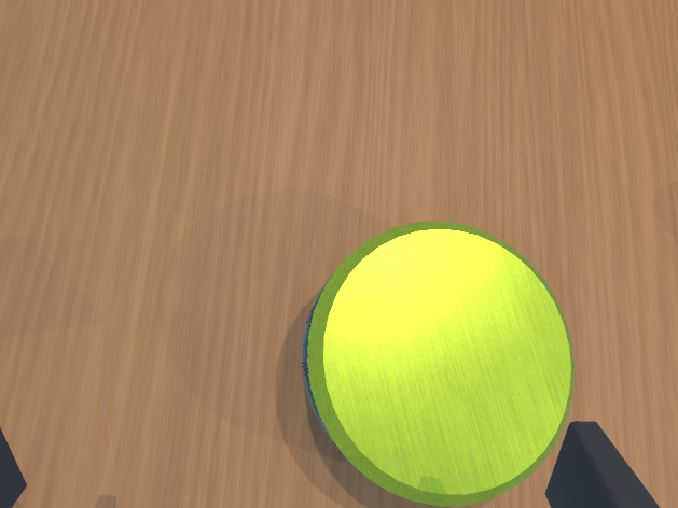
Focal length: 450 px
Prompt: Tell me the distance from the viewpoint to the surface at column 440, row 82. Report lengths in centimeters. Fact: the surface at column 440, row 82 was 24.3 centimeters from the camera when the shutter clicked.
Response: 24.3 centimeters

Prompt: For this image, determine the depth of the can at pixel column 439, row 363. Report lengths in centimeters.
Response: 16.4 centimeters

